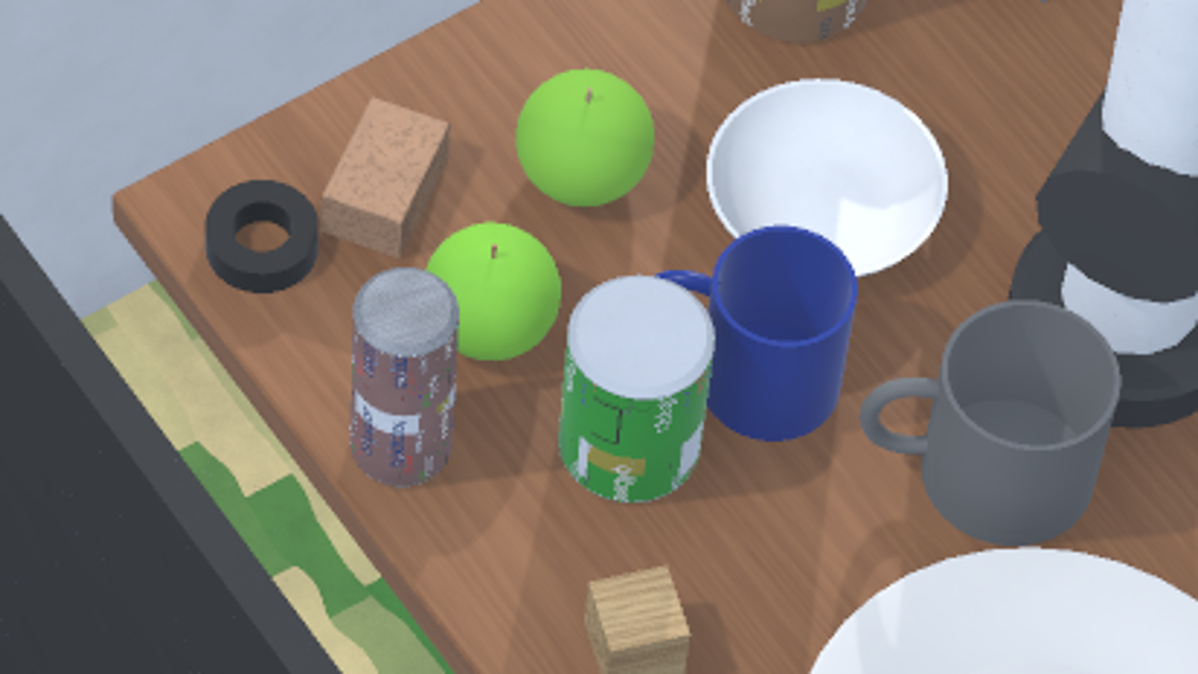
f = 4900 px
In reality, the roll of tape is 6 centimeters wide.
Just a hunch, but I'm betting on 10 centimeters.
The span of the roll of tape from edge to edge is 6 centimeters.
